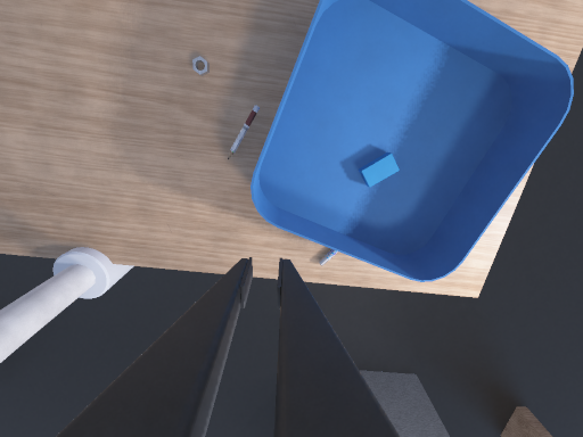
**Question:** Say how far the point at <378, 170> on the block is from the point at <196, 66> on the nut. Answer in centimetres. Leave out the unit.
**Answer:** 29.1

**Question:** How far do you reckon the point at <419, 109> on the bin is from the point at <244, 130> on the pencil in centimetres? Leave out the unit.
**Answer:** 25.6

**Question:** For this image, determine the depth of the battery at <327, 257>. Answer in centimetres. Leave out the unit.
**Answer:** 43.9

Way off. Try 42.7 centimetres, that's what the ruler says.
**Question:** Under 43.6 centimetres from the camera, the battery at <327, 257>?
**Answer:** Yep

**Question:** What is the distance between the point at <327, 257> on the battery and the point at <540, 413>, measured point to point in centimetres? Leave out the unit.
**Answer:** 257.3

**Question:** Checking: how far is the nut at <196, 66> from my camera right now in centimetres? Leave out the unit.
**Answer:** 33.6

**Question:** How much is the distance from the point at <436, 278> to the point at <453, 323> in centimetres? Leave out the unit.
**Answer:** 152

